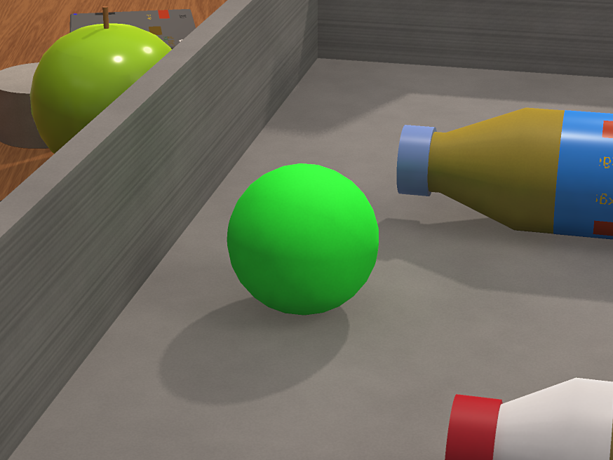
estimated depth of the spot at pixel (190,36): 60.2 cm
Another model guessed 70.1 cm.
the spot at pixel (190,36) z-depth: 60.2 cm
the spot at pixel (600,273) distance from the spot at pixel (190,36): 20.6 cm
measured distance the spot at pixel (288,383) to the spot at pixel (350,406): 2.6 cm
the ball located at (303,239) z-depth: 48.1 cm
